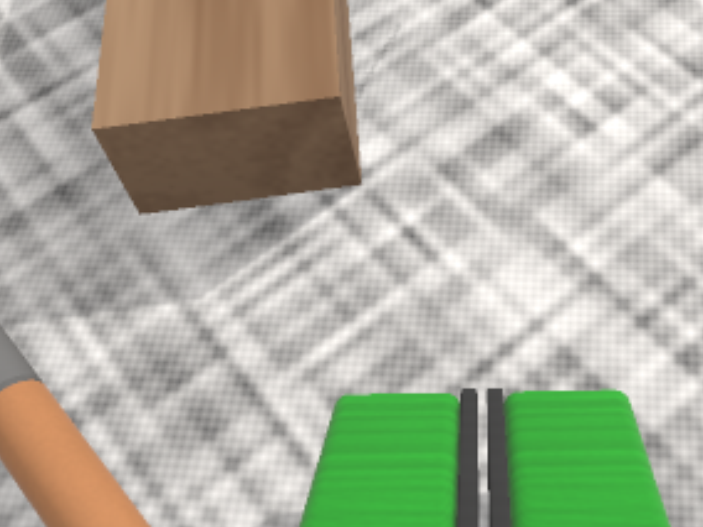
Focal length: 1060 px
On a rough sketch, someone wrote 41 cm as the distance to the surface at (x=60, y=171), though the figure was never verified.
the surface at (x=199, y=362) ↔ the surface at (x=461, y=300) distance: 3 cm
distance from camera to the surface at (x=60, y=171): 16 cm
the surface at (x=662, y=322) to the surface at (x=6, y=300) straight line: 9 cm
